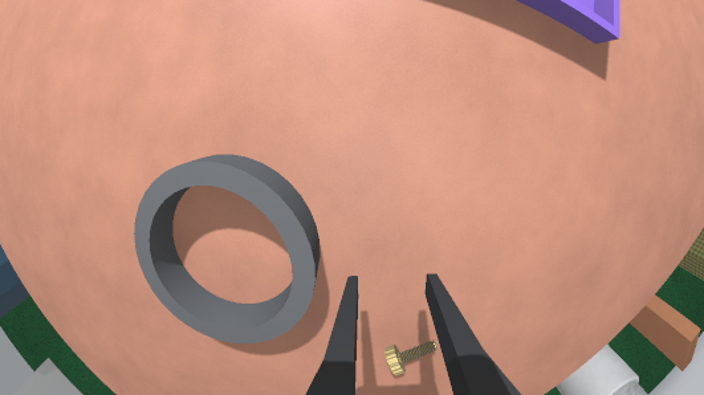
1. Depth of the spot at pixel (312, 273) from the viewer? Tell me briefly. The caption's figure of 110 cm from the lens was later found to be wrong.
Approximately 12.7 cm.
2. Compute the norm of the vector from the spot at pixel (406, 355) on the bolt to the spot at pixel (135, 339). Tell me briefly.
It comes to 20.3 cm.
